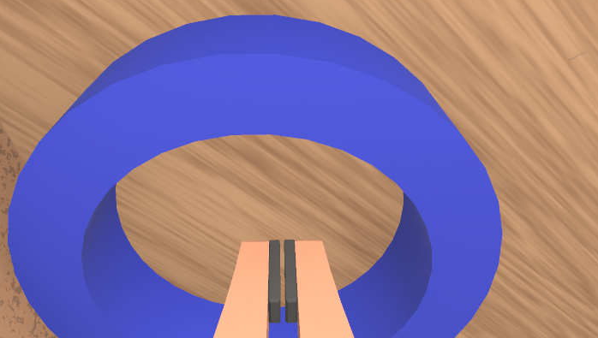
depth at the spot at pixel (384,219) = 119 mm
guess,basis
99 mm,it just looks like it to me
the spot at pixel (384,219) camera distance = 119 mm
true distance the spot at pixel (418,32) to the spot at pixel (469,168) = 31 mm
